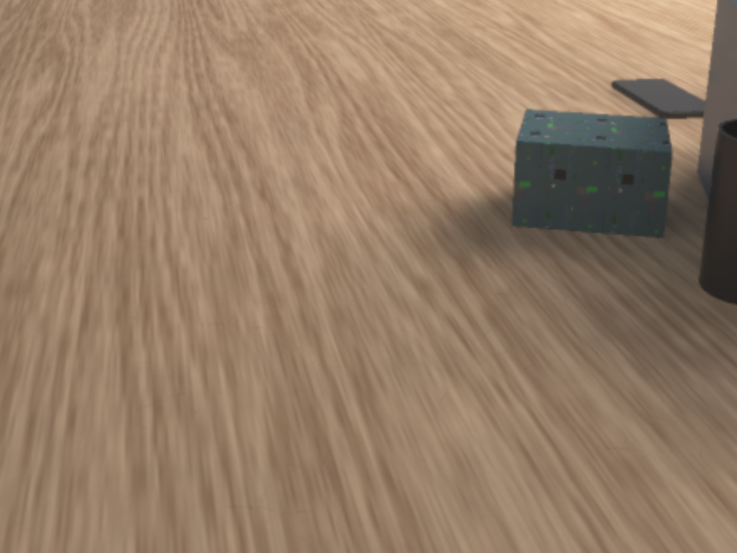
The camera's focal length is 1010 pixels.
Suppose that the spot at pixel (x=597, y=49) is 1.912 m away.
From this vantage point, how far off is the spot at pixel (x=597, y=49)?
1.912 m.

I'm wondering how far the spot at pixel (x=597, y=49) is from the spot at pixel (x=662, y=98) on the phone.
0.415 m.

